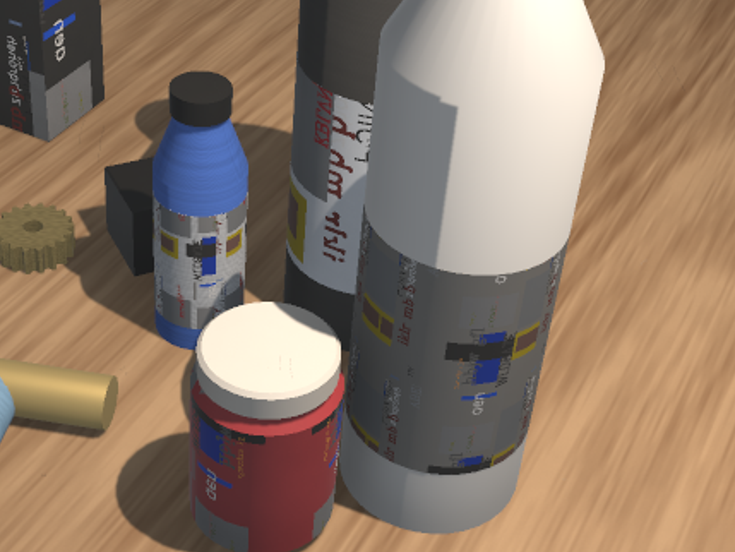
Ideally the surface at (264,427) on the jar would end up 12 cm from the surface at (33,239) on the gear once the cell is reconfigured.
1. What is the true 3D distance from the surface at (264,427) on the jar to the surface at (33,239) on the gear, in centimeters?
25.3
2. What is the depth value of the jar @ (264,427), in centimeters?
56.3
